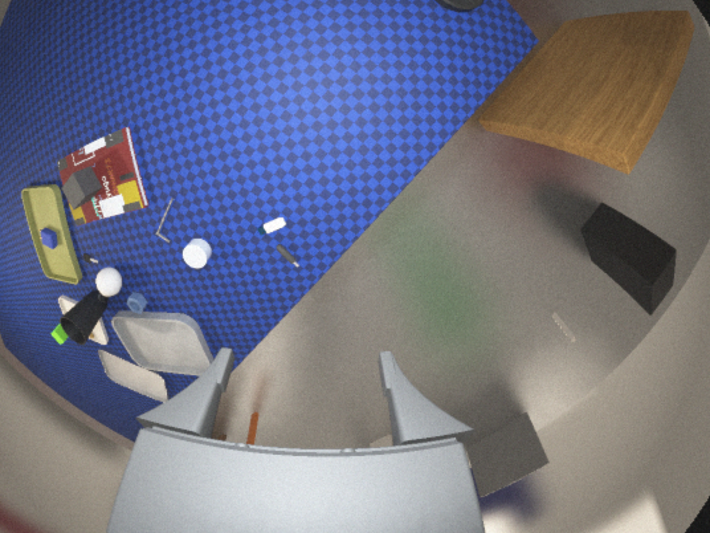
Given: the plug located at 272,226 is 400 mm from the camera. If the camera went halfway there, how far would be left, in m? It works out to 0.2 meters.
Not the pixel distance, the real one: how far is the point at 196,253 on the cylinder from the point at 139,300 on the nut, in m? Measured point to point, the point at 196,253 on the cylinder and the point at 139,300 on the nut are 0.205 meters apart.
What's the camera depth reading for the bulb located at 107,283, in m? The range from the camera to the bulb located at 107,283 is 0.373 meters.
